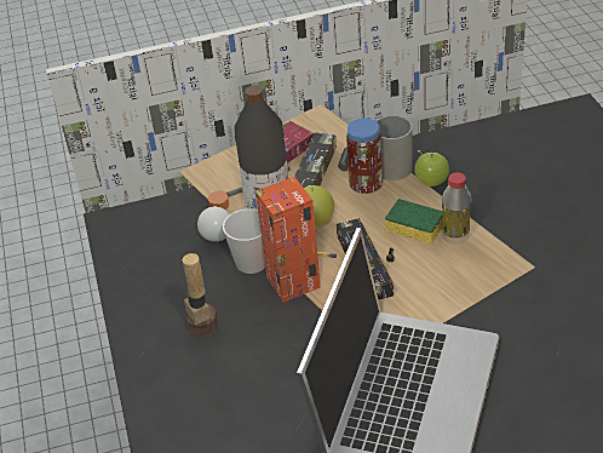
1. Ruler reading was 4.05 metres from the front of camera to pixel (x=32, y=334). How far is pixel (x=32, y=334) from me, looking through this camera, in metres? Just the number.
4.05
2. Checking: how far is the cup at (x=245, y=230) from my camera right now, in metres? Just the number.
2.71
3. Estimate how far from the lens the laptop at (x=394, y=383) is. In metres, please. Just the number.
2.37
